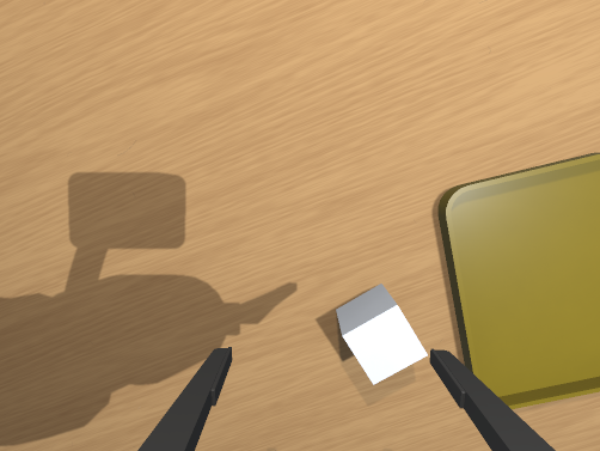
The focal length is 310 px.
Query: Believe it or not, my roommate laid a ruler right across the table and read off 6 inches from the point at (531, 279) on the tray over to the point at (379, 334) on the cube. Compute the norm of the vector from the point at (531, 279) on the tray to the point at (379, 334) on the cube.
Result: 6 inches
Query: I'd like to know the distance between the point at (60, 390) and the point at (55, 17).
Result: 13.1 inches
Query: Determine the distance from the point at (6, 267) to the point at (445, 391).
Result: 16.7 inches
